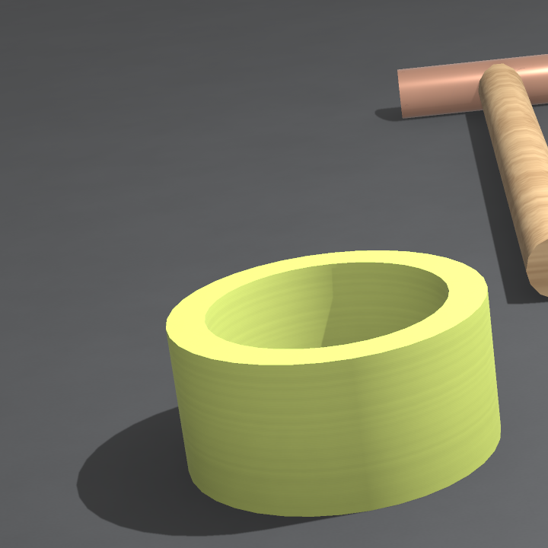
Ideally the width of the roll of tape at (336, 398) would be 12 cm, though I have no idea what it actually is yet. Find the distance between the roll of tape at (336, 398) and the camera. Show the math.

True size ≈ 9.7 cm
Edges: (178, 405), (494, 362)
Apparent size = √((494 − 178)² + (405 − 362)²) = 319 px
Focal length ≈ 1730 px
Distance = focal length × true size / apparent size = 1730 × 9.7 / 319 = 52.6 cm
